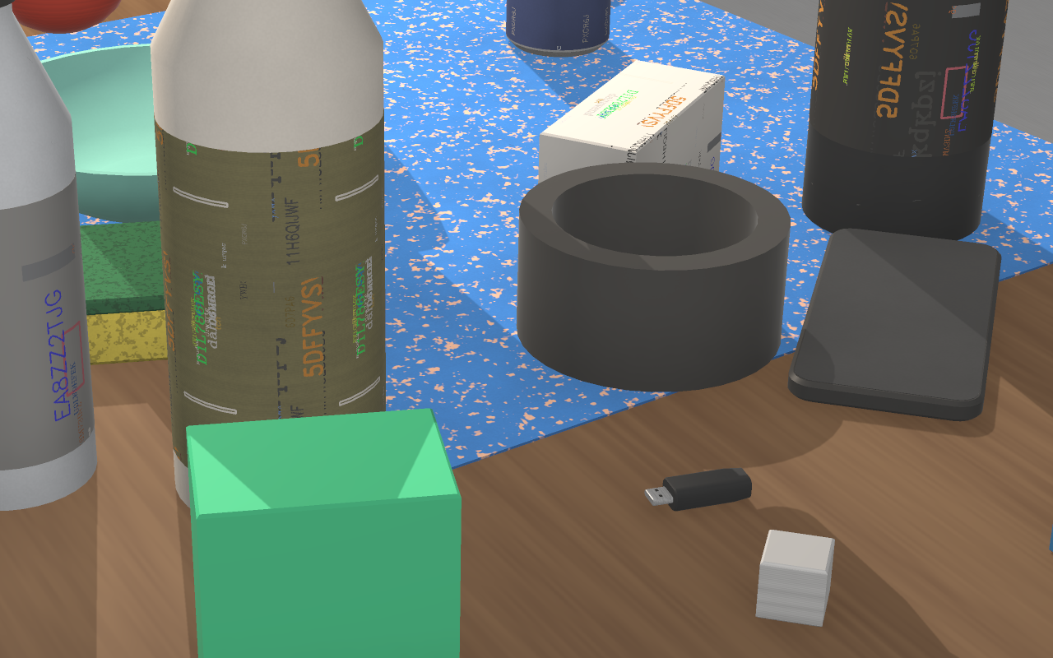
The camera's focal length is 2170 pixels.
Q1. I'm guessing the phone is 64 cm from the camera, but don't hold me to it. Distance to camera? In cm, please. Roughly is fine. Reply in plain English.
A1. 81 cm, roughly.

